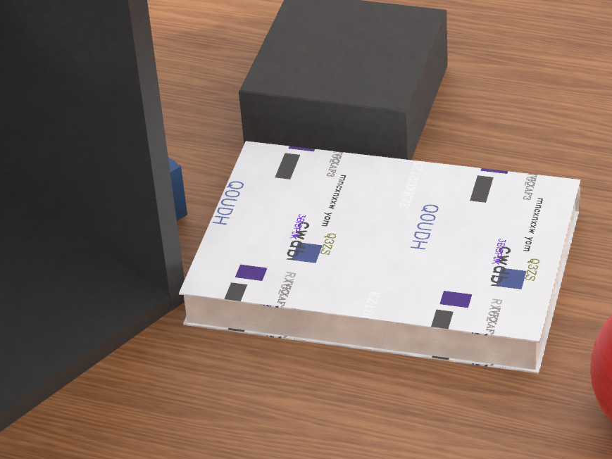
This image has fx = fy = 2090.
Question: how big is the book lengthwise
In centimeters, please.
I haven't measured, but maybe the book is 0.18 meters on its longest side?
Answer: 19.9 cm or so.

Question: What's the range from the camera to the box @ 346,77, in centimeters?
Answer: Roughly 123.2 cm.

